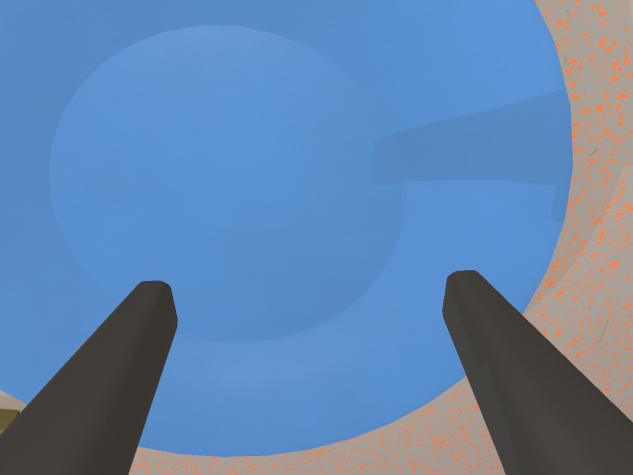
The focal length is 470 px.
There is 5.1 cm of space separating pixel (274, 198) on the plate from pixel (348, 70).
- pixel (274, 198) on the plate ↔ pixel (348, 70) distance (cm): 5.1
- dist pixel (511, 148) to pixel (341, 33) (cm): 6.4
